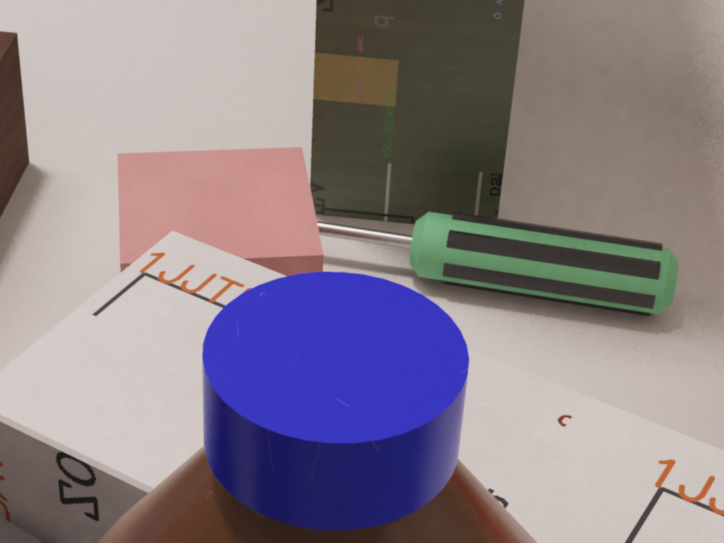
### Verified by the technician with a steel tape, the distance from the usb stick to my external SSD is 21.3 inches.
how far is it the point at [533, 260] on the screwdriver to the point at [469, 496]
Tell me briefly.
About 9.4 inches, straight-line.

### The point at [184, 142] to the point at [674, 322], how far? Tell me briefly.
Roughly 6.5 inches in a straight line.

